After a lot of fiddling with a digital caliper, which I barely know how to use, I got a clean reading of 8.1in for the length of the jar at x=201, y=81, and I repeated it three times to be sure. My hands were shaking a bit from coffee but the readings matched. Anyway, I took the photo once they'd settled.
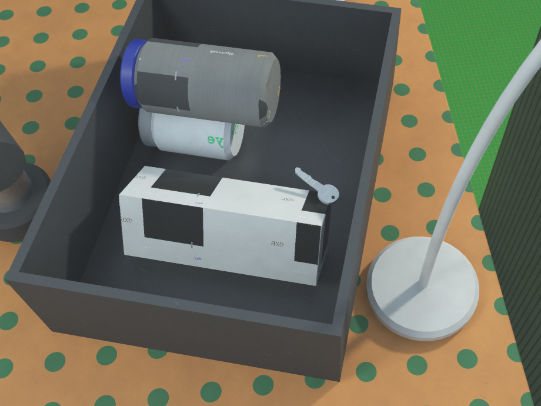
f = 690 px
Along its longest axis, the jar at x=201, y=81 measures 8.1in.
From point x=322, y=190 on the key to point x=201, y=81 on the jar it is 8.1in.
